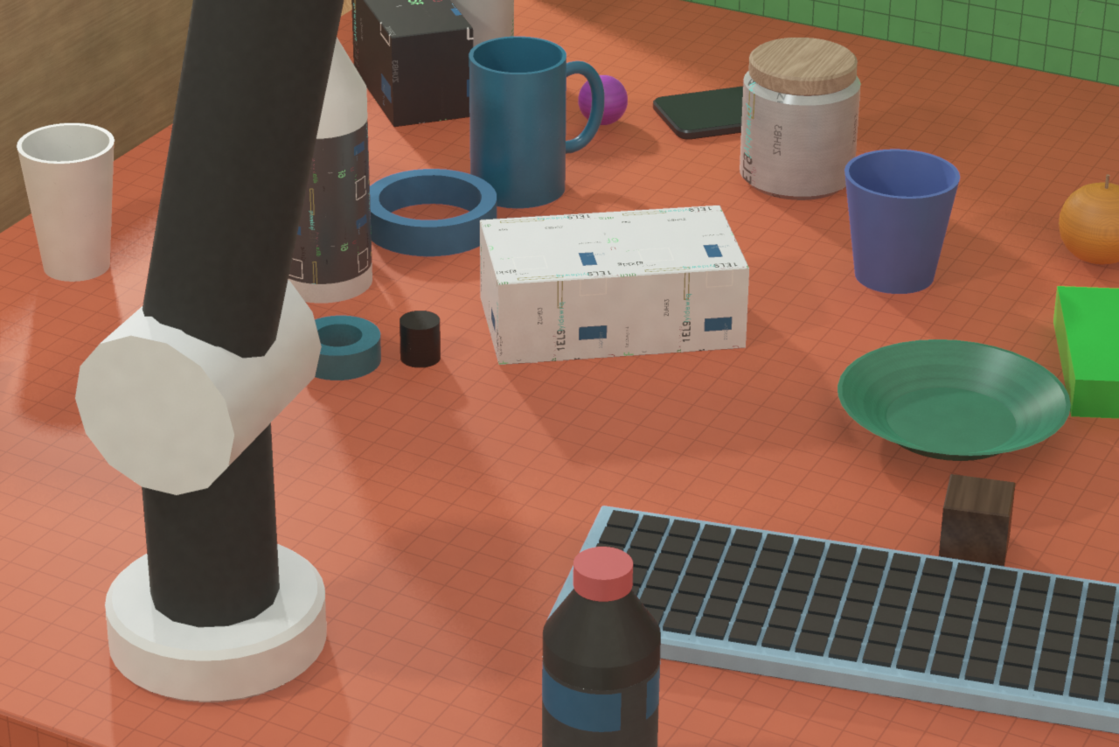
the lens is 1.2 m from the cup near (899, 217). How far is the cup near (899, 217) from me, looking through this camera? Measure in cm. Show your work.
Depth ≈ 120.0 cm, as given
Answer: 120.0 cm
